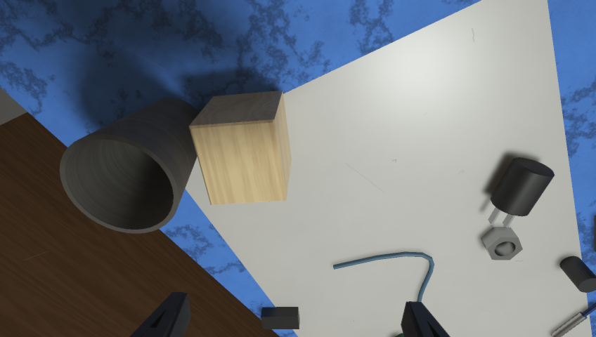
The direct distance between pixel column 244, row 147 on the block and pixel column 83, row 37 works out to 5.6 in.
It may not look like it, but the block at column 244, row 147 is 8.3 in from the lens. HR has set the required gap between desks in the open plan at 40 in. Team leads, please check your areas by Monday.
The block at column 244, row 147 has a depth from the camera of 8.3 in.
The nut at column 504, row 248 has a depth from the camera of 12.2 in.
